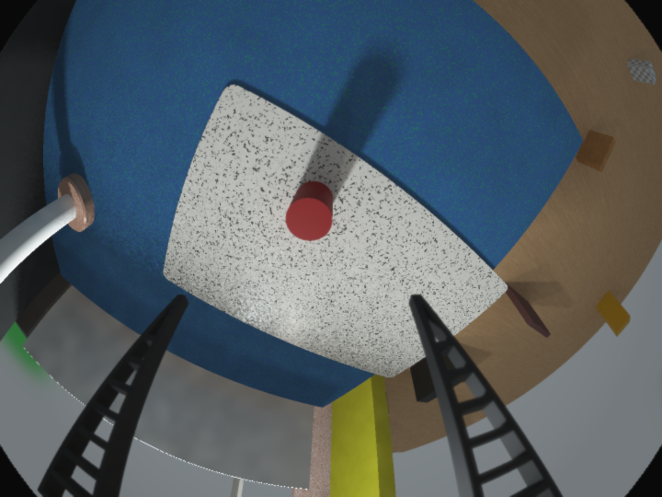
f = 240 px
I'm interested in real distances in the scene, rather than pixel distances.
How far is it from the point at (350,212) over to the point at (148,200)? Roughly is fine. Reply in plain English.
roughly 24 cm

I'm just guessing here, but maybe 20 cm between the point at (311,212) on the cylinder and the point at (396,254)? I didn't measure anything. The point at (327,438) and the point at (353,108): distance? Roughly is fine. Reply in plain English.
My estimate is 229 cm.

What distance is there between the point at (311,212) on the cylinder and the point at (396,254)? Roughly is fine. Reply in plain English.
12 cm or so.

